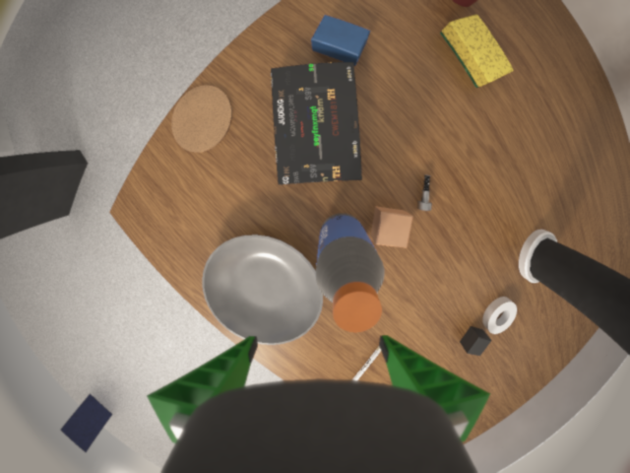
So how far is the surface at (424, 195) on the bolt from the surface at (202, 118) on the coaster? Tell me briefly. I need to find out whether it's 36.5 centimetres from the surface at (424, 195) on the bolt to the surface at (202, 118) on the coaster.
Around 29.9 centimetres.

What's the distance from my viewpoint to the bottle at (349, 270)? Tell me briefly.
16.6 centimetres from the camera.

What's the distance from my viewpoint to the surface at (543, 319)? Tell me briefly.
Close to 34.2 centimetres.

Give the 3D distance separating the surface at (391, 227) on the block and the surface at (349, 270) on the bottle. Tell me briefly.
12.5 centimetres or so.

